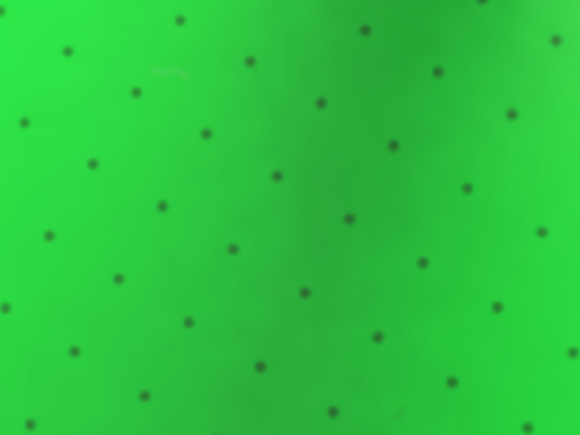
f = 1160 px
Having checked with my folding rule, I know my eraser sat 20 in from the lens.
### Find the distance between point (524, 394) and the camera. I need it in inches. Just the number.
7.7

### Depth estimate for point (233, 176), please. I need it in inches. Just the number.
8.4

